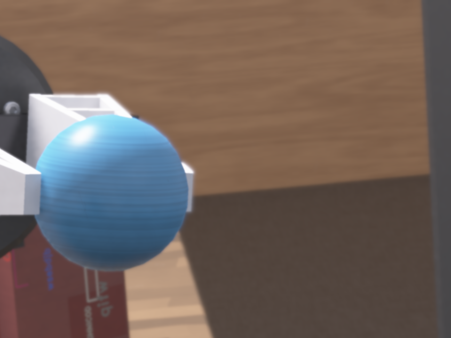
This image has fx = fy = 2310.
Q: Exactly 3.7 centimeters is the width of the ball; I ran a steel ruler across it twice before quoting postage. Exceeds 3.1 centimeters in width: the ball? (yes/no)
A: yes
